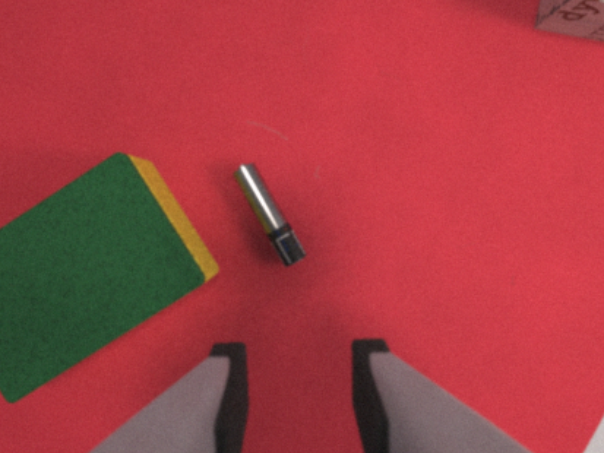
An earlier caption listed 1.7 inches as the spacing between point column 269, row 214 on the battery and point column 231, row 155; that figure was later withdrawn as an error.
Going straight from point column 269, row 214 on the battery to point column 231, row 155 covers 1.2 inches.
